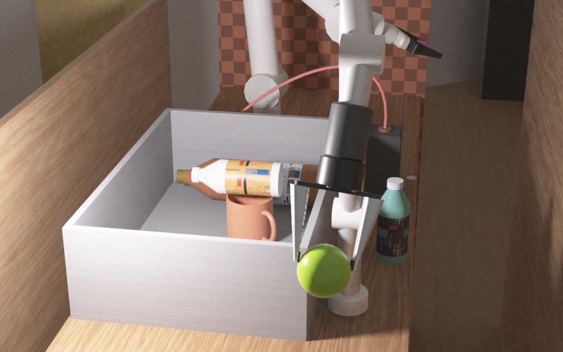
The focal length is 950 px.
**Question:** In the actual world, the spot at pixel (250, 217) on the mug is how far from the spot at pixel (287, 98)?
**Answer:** 3.1 feet

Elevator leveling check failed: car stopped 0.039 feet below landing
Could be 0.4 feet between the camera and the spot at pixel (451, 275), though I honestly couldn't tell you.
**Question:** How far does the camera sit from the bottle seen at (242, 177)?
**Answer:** 5.8 feet

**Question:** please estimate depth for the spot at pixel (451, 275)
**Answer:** 10.8 feet

